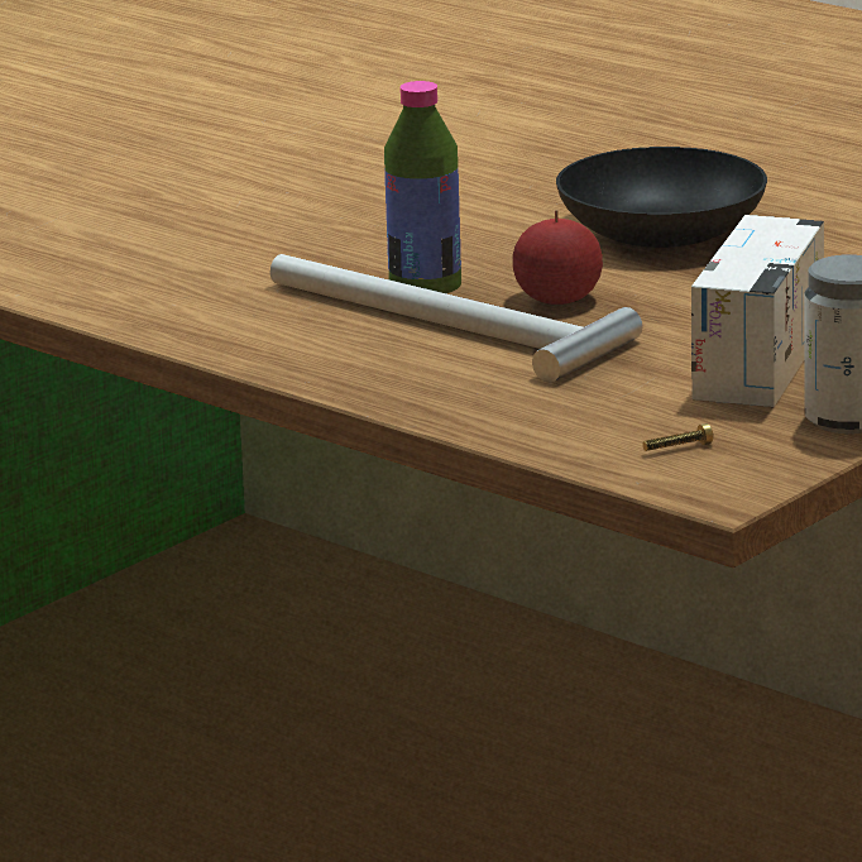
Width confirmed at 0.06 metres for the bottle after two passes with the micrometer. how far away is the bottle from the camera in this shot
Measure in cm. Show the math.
Real size ≈ 6.0 cm, as given
Opposite edges: (386, 188), (458, 186)
Size in the image = √((458 − 386)² + (188 − 186)²) = 72 px
Focal length ≈ 3780 px
Distance = focal length × real size ÷ size in the image = 3780 × 6.0 ÷ 72 = 315.0 cm
